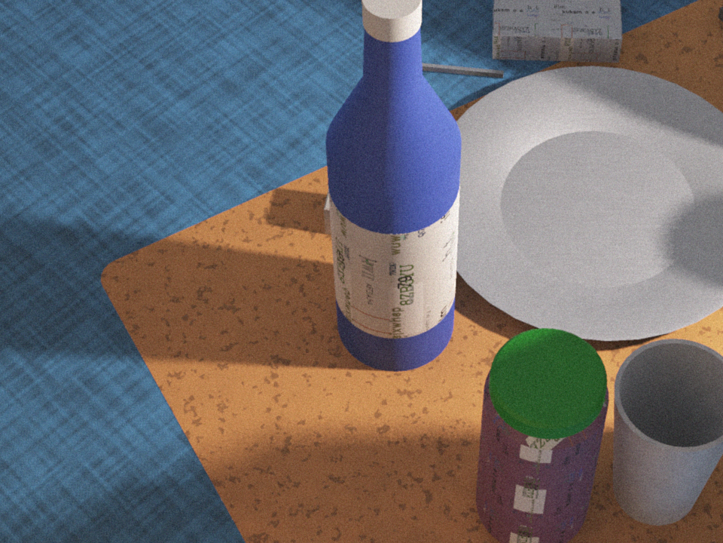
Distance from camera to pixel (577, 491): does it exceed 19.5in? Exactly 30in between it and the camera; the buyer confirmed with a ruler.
yes
